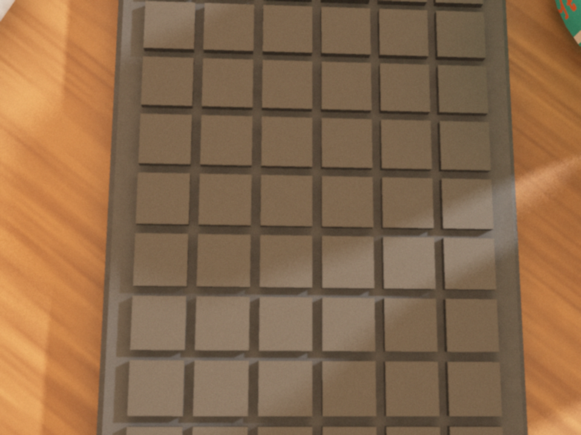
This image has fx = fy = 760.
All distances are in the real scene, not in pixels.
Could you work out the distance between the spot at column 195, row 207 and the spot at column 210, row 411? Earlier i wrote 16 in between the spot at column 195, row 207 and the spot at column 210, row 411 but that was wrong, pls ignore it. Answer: 2.4 in.
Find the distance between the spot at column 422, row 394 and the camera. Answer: 8.9 in.
